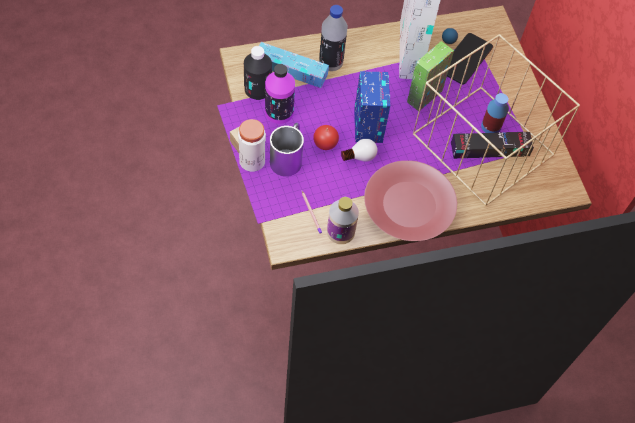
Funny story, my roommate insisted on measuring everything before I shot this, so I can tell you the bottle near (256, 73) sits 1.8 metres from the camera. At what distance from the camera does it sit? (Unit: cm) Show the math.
Depth = 180.0 cm (given)
No estimate is needed, so the answer is 180.0 cm.
